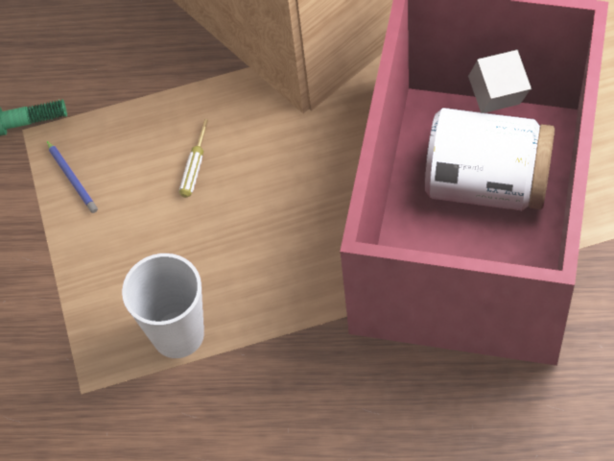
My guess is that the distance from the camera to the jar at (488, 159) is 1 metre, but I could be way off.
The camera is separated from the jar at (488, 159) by 1.33 metres.
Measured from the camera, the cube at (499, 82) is 1.34 metres away.
